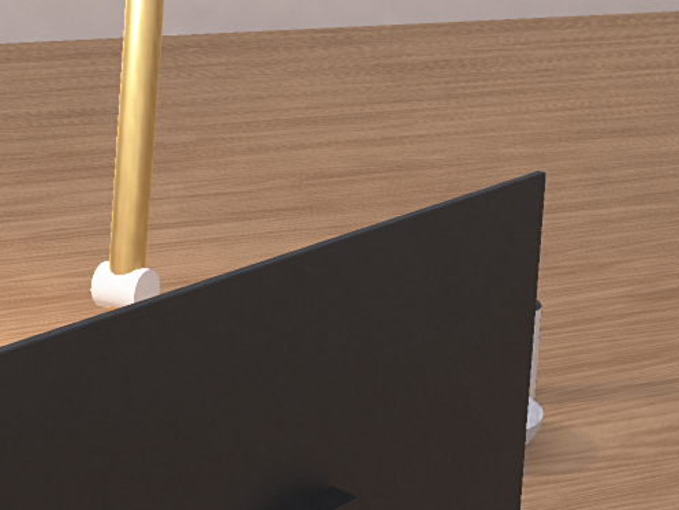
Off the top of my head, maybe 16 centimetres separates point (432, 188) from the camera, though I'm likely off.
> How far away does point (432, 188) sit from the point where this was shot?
282.5 centimetres.
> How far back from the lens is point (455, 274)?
111.3 centimetres.
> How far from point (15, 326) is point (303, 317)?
119.2 centimetres.
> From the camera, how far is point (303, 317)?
98.7 centimetres.
